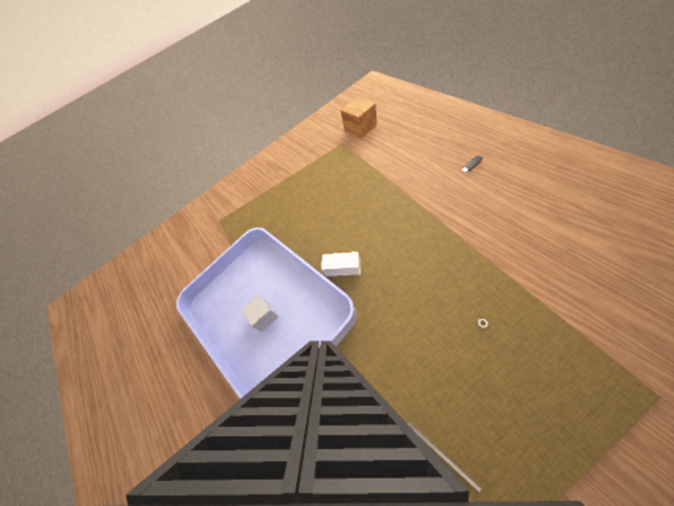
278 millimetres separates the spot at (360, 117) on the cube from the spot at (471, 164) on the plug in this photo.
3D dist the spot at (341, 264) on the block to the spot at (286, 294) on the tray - 120 millimetres
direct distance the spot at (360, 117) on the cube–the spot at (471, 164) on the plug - 278 millimetres
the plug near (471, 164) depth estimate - 553 millimetres
